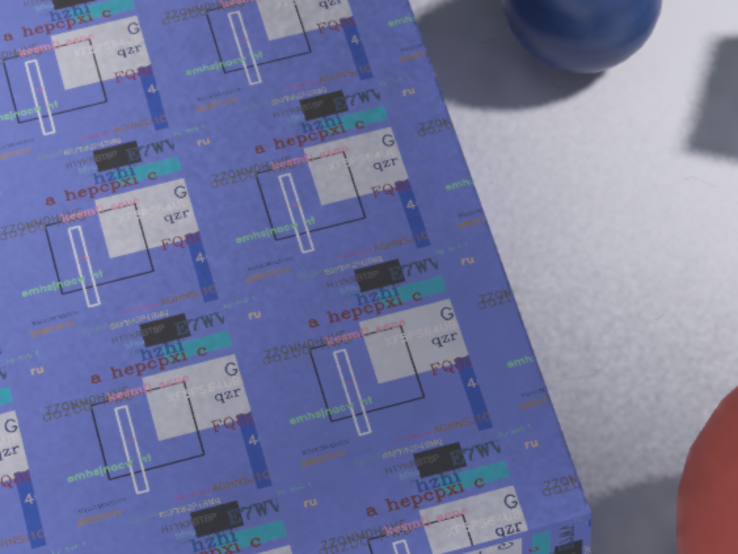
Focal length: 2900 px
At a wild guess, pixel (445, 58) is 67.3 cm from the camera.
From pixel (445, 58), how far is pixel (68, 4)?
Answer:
Around 11.7 cm
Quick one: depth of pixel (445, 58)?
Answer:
Around 78.7 cm
